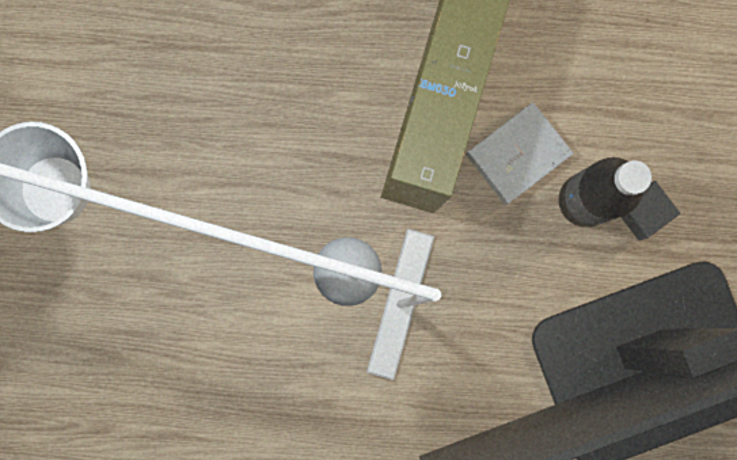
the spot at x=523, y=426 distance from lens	4 ft
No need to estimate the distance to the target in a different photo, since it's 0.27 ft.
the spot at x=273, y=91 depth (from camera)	5 ft
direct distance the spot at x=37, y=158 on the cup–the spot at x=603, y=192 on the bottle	2 ft
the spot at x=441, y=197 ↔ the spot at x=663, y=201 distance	1 ft
